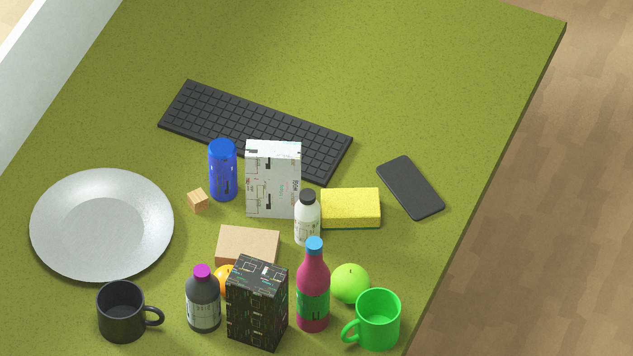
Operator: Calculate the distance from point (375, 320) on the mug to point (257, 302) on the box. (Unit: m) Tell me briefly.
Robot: Somewhere around 0.26m.
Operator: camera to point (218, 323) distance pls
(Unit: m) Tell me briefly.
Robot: The depth is 3.57m.
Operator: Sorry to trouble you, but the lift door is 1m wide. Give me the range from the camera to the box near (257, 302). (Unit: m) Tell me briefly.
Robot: That's 3.45m.
